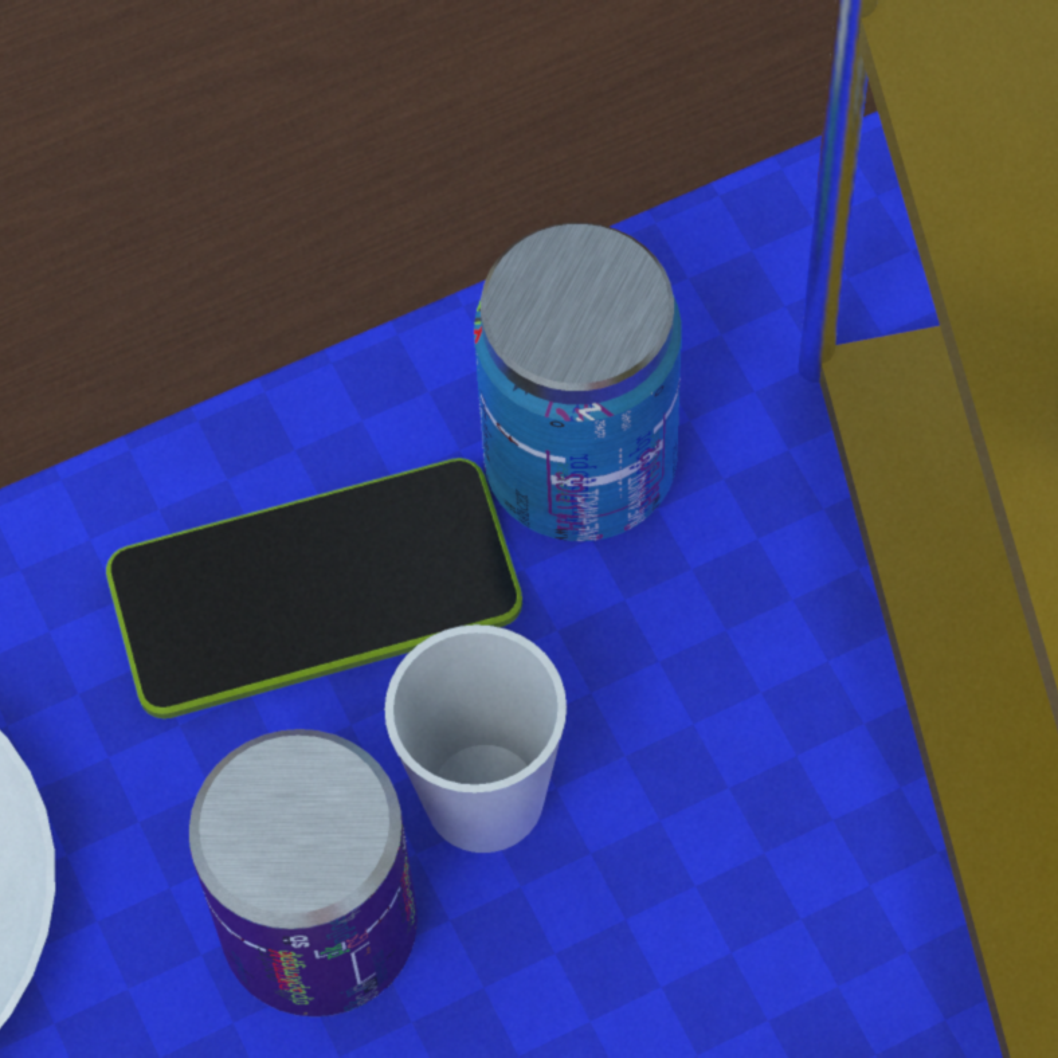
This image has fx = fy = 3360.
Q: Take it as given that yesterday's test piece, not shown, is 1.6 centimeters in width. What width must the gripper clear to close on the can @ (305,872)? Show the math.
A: Depth: about 116.4 cm
Edge pixels: (206, 898), (405, 848)
Size in the image = sqrt((405 - 206)^2 + (898 - 848)^2) = 205 px
Actual size = depth * size in the image / focal length = 116.4 * 205 / 3360 = 7.1 cm
